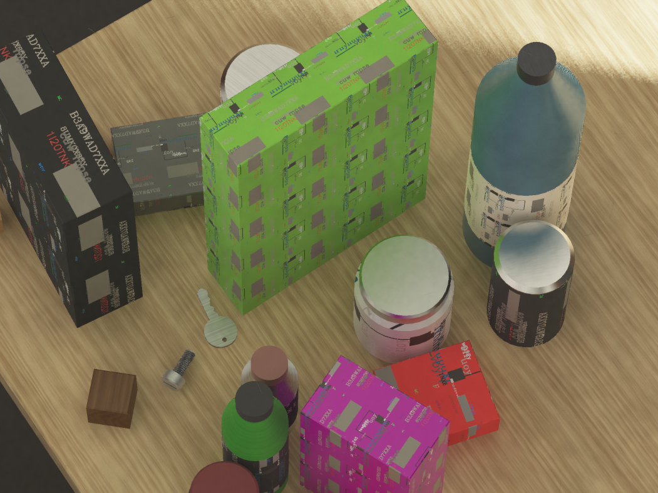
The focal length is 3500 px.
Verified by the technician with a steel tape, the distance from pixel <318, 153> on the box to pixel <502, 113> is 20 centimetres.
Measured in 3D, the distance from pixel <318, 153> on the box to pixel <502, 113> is 20 centimetres.
